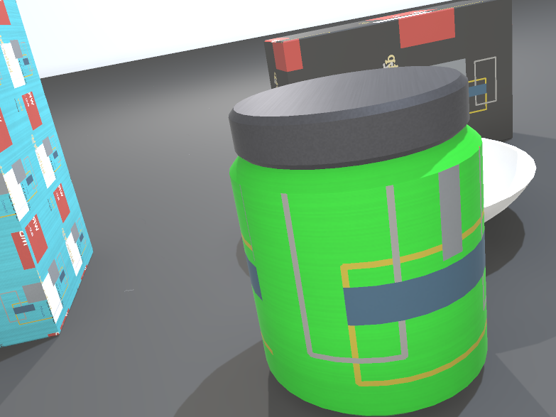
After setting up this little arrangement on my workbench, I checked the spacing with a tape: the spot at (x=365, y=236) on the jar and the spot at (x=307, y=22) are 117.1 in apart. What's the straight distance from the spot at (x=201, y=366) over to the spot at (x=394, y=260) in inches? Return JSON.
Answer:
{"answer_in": 4}
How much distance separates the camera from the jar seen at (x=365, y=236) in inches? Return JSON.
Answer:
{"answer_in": 5.5}
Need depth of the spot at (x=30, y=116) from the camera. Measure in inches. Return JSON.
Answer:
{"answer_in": 10.4}
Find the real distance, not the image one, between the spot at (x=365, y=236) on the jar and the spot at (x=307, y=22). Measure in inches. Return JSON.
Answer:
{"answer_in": 117.1}
